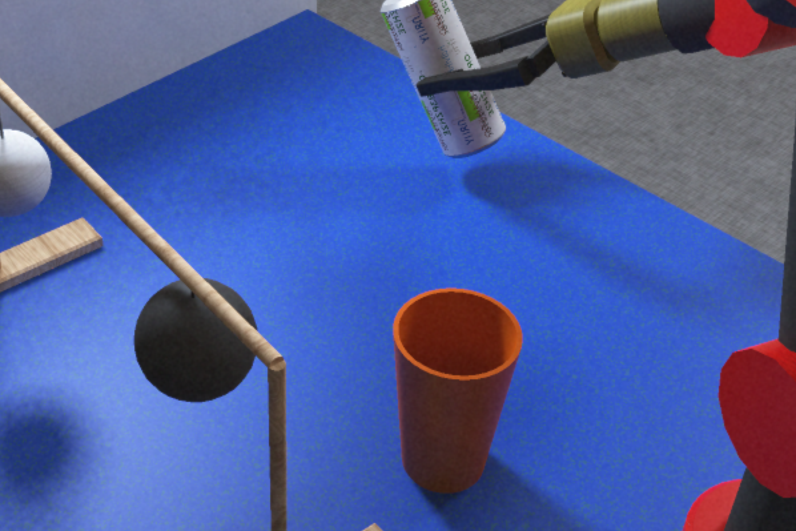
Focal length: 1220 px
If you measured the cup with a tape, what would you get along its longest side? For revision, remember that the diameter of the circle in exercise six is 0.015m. 0.122m
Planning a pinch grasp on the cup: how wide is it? 0.064m
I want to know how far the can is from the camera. 0.928m
